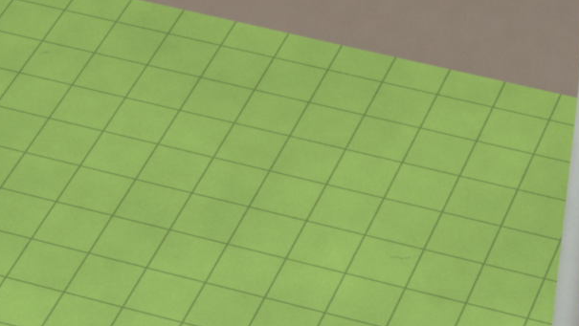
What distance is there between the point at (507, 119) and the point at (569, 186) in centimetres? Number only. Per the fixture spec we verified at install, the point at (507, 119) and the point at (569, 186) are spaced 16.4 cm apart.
16.4
